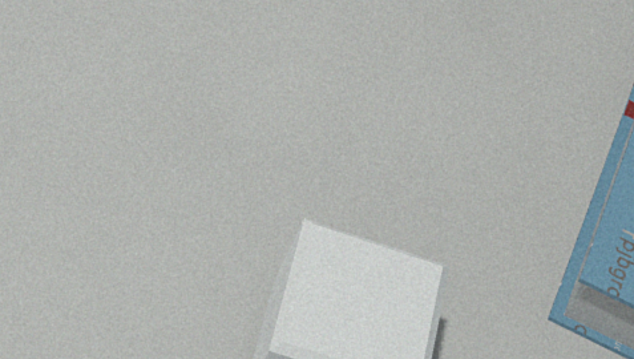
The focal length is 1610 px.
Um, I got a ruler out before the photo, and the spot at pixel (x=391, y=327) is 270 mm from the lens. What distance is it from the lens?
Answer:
It's 270 mm away.
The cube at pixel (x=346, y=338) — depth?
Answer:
267 mm.
